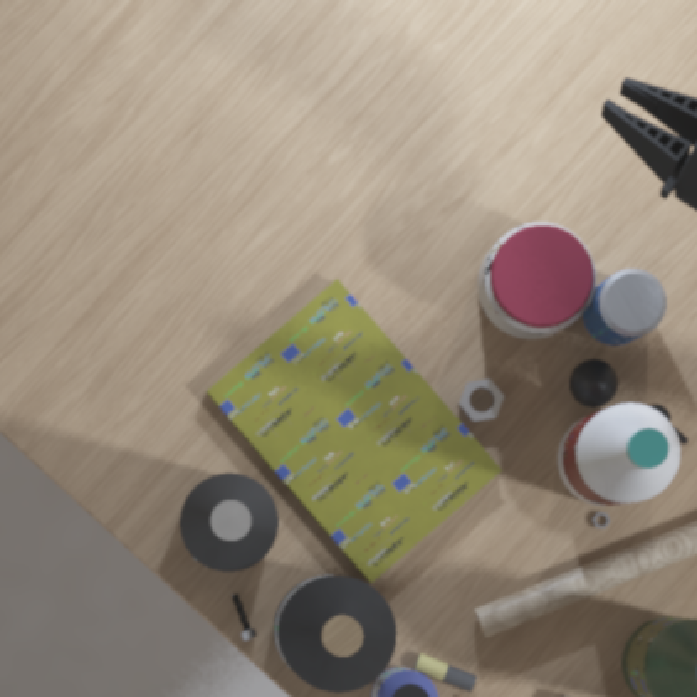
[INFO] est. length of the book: 0.2 m
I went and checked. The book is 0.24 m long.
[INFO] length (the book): 0.24 m
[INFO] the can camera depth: 3.48 m
